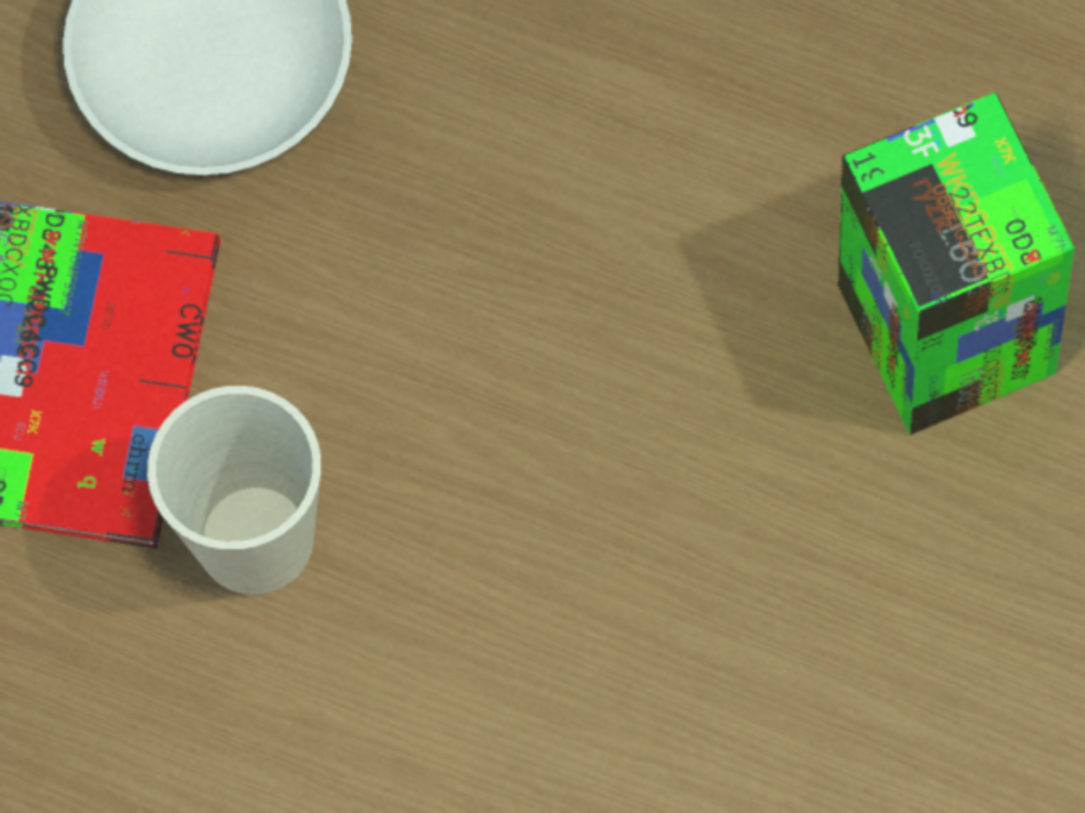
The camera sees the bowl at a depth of 7 ft.
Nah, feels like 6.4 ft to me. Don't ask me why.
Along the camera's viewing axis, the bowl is 7 ft out.
